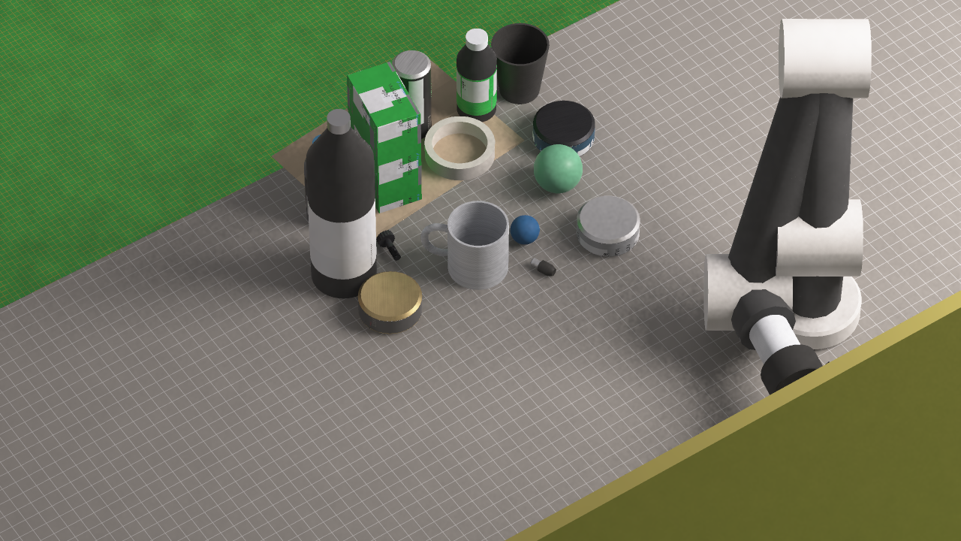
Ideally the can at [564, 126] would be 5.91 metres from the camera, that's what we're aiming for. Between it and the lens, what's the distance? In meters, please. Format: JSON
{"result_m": 5.63}

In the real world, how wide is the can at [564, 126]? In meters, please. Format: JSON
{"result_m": 0.08}

